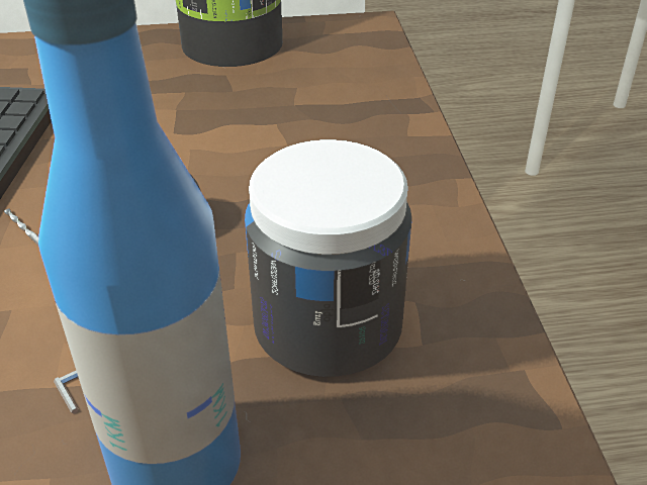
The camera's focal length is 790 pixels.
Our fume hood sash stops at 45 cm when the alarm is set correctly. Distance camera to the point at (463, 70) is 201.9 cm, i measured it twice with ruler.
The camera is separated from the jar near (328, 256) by 34.9 cm.
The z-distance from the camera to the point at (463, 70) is 201.9 cm.
